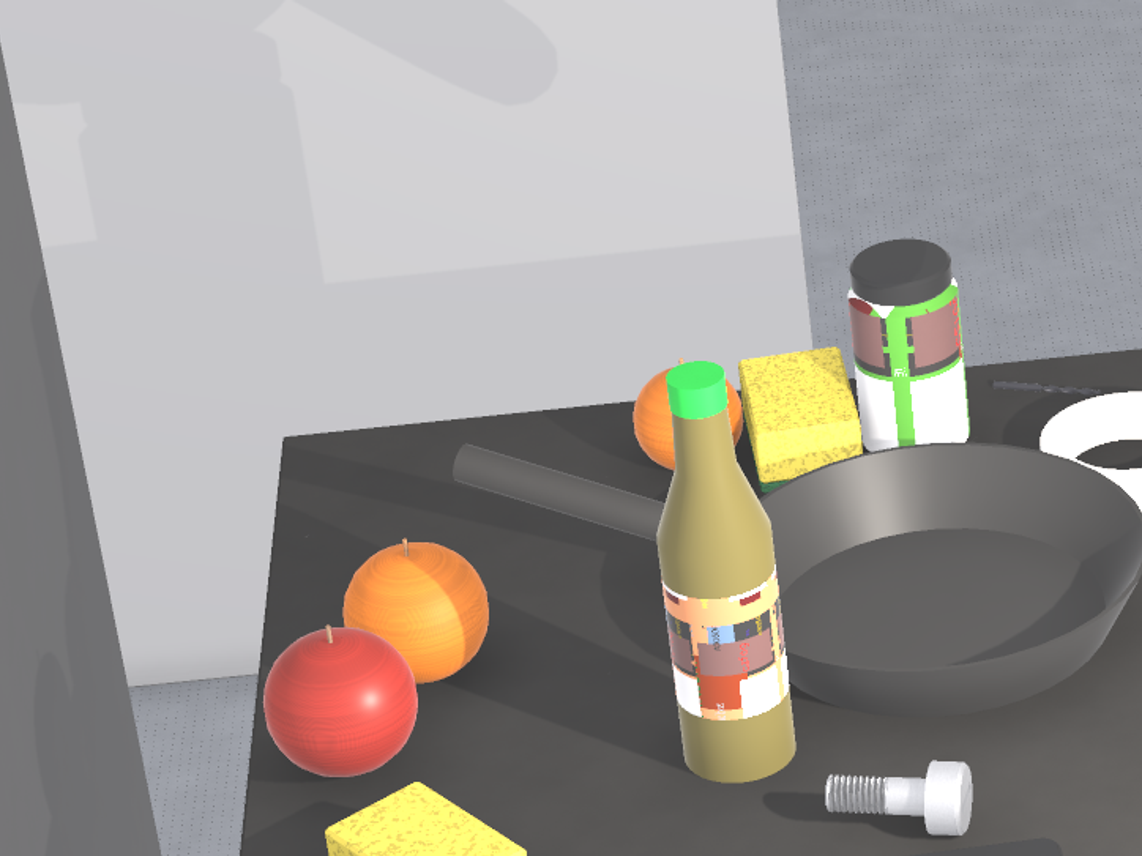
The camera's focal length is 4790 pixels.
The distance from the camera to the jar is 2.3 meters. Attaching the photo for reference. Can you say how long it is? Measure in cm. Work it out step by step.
Distance from the camera ≈ 230.0 cm (from the question)
Endpoints: (897, 239), (917, 443)
Size in pixels = √((917 - 897)² + (443 - 239)²) = 205 px
Physical size = distance from the camera × size in pixels / focal length = 230.0 × 205 / 4790 = 9.8 cm
